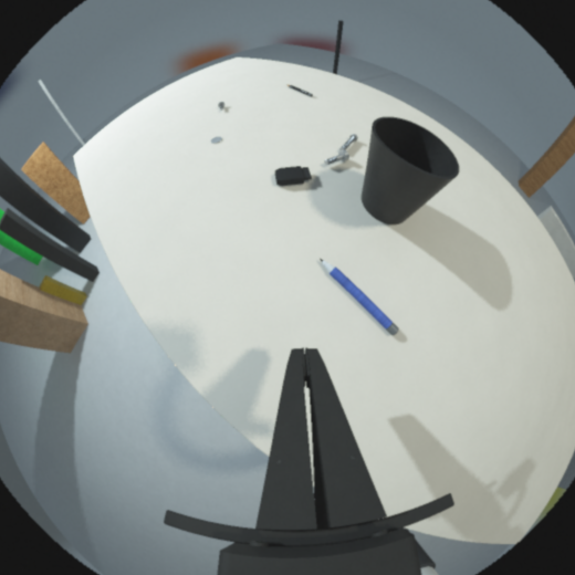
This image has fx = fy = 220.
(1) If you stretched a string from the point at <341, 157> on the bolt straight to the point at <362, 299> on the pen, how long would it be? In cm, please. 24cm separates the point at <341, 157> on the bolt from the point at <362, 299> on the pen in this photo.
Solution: 24cm.
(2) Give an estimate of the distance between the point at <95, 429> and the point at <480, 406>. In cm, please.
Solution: 234.9cm.
